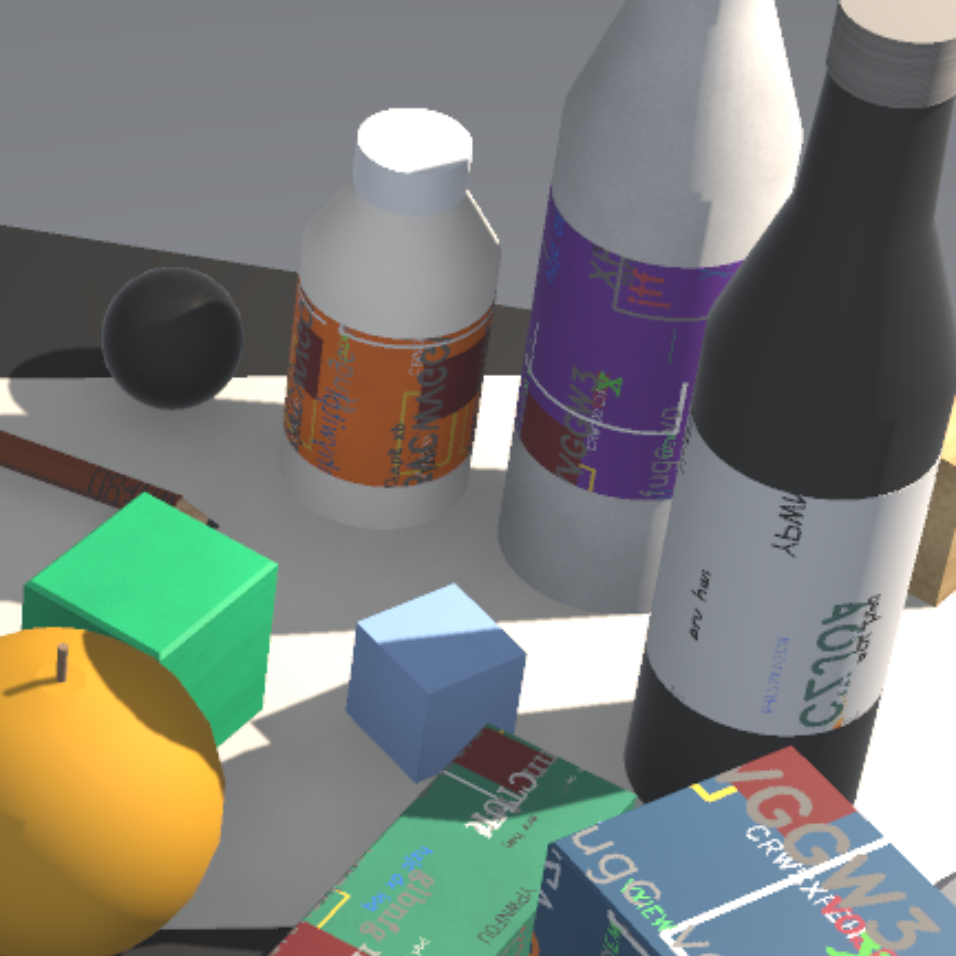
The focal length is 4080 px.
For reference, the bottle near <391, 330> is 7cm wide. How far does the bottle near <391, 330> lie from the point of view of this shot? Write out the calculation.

Actual span ≈ 7.0 cm (as stated)
Edge pixels: (296, 306), (489, 330)
Apparent span = √((489 − 296)² + (330 − 306)²) = 194 px
Depth = focal length × actual span ÷ apparent span = 4080 × 7.0 ÷ 194 = 147.2 cm
